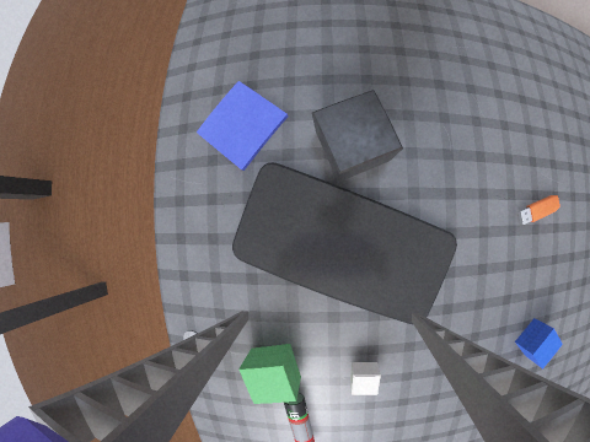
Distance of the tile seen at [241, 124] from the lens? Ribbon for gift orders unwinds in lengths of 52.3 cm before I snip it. 18.9 cm
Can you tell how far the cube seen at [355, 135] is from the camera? 14.2 cm
